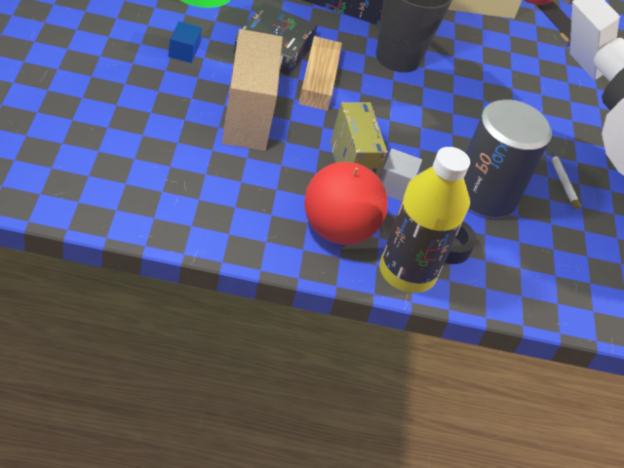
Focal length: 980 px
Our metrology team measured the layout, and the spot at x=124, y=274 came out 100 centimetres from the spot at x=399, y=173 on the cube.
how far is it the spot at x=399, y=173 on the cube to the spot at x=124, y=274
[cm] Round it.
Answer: The direct distance between the spot at x=399, y=173 on the cube and the spot at x=124, y=274 works out to 100 centimetres.
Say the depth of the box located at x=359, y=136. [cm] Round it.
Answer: The z-distance from the camera to the box located at x=359, y=136 is 112 centimetres.
